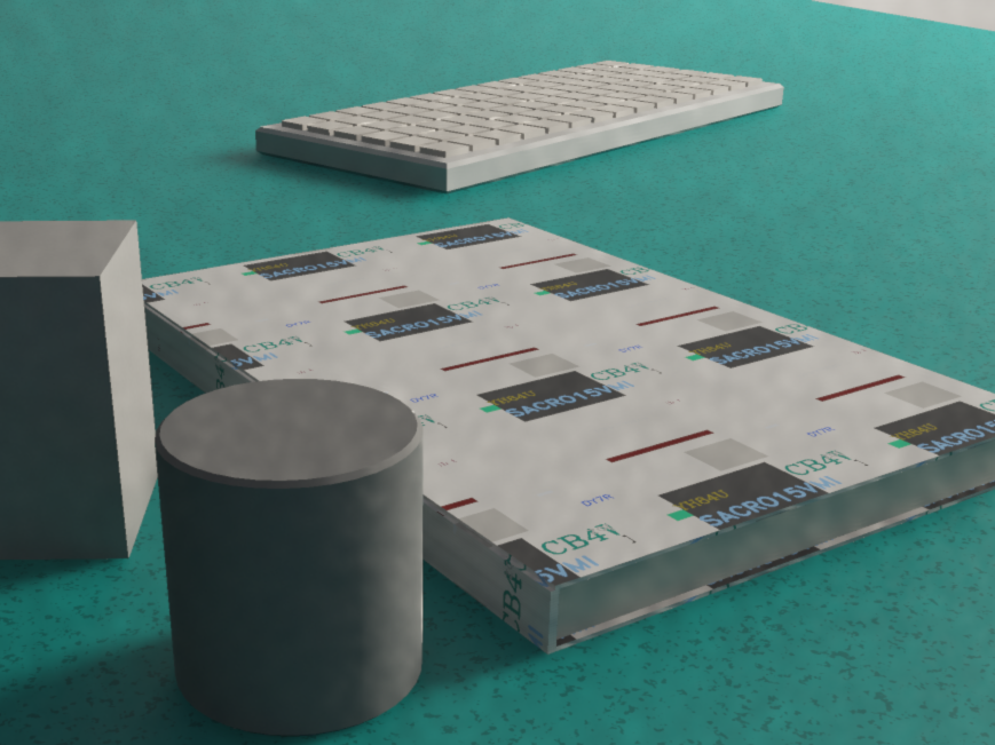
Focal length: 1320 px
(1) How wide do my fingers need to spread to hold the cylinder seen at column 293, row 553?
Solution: 44 millimeters.
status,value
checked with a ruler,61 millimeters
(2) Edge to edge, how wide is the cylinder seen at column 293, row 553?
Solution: 61 millimeters.
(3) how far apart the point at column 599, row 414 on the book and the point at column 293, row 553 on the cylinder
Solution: 179 millimeters.
